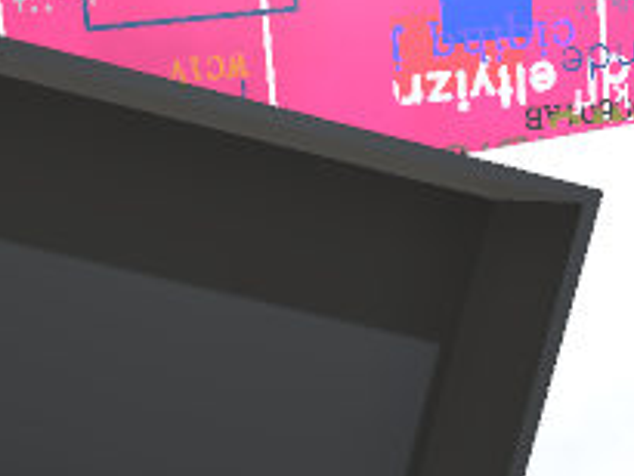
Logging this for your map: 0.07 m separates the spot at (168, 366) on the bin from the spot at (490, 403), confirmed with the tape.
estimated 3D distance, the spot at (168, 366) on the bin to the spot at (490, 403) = 0.07 m
